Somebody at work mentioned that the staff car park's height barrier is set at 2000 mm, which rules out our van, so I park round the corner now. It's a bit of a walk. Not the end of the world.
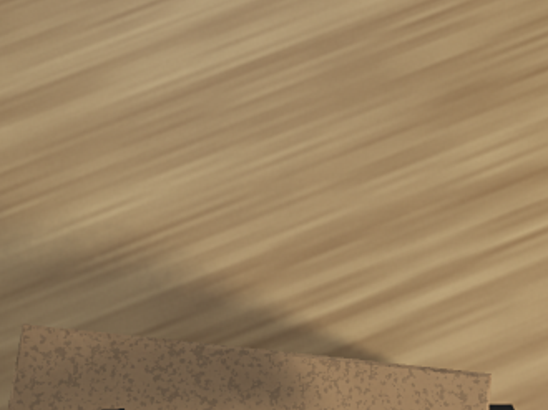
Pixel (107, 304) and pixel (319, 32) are 123 mm apart.
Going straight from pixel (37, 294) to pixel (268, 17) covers 128 mm.
